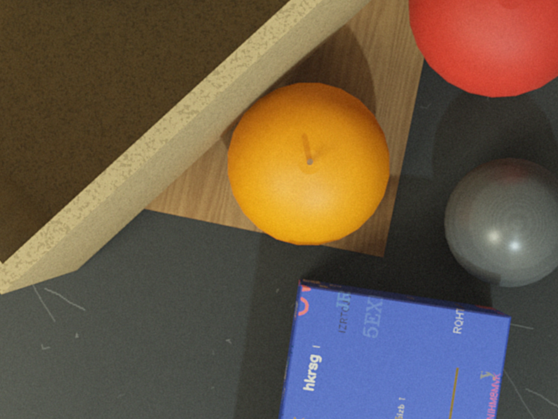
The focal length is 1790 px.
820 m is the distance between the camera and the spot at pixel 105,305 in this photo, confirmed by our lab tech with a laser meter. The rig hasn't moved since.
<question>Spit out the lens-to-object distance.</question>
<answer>820 m can't be right. It looks like about 816 millimeters.</answer>
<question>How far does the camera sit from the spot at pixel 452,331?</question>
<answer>The depth is 750 millimeters.</answer>
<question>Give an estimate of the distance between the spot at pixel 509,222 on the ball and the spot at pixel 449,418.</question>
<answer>About 86 millimeters, straight-line.</answer>
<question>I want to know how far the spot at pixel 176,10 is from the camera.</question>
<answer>Estimated at 812 millimeters.</answer>
